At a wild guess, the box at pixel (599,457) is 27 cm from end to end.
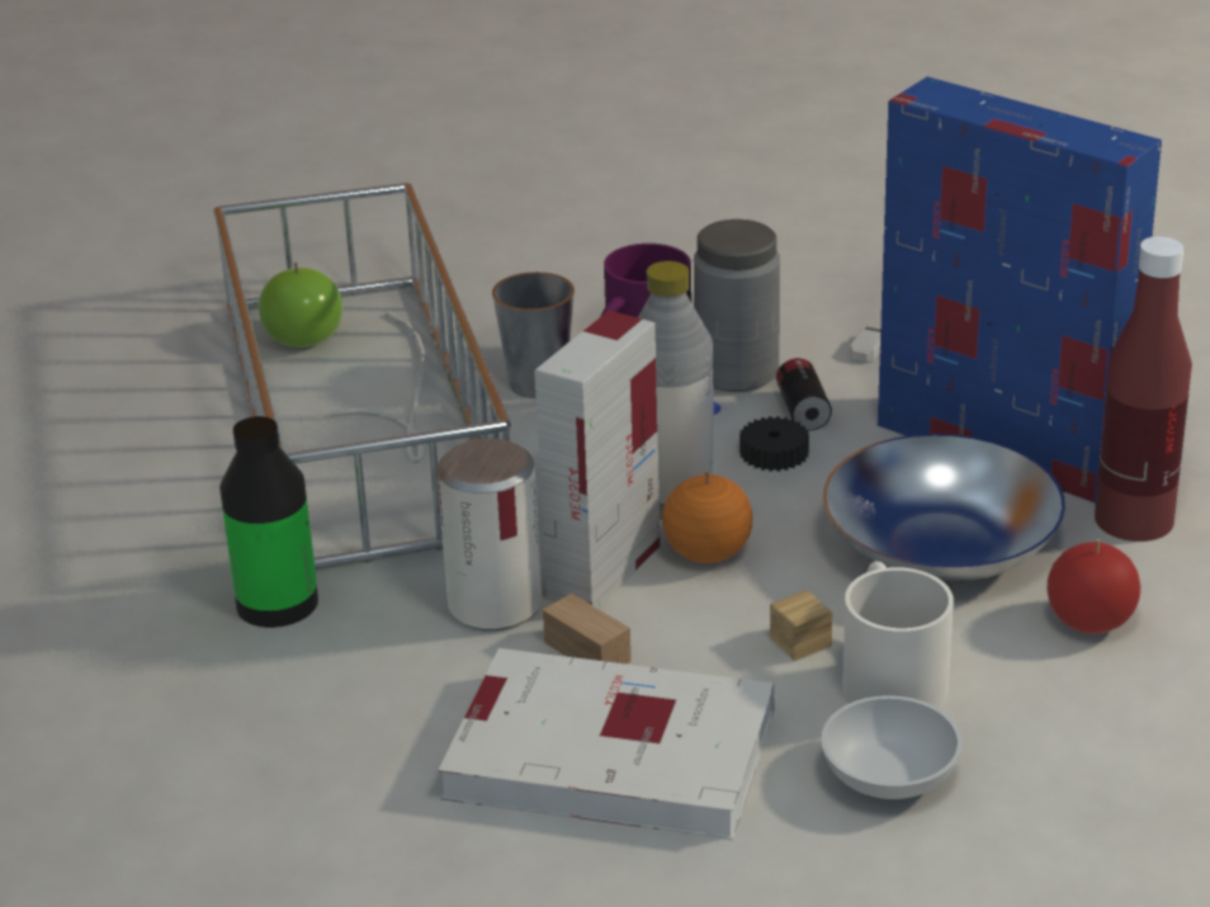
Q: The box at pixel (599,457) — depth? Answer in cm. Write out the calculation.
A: Real span ~ 20.2 cm
Edges: (594, 323), (600, 604)
Span in pixels = sqrt((600 - 594)**2 + (604 - 323)**2) = 281 px
Focal length ~ 2330 px
Depth = focal length * real span / span in pixels = 2330 * 20.2 / 281 = 167.5 cm
